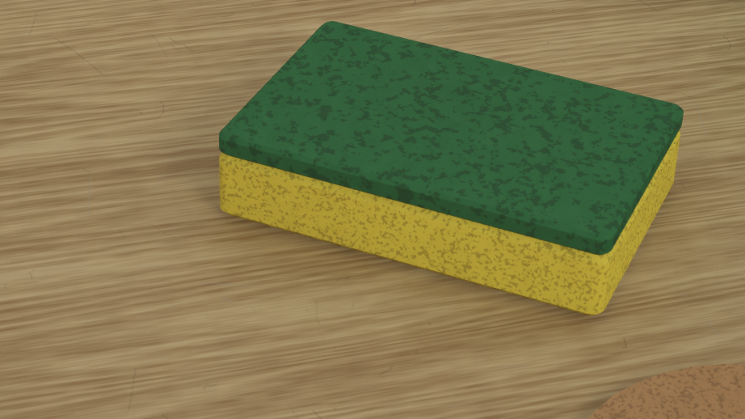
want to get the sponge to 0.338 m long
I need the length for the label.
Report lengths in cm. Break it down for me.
Distance from the camera ~ 50.1 cm
Edges: (248, 102), (655, 216)
Span in pixels = sqrt((655 - 248)**2 + (216 - 102)**2) = 423 px
Focal length ~ 1880 px
True span = distance from the camera * span in pixels / focal length = 50.1 * 423 / 1880 = 11.3 cm
